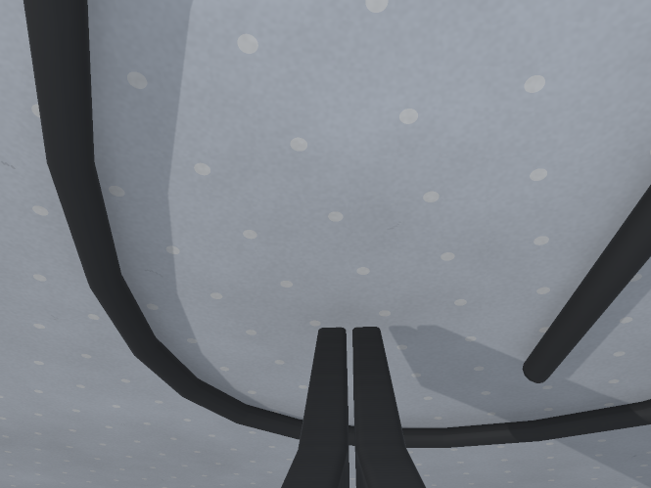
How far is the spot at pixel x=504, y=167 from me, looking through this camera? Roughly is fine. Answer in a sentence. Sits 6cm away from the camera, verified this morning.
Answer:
It's 6cm.
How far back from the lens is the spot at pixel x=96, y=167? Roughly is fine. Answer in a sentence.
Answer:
The camera is 6cm from the spot at pixel x=96, y=167.
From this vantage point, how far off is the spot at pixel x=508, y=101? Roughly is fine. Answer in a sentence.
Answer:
The depth is 5cm.
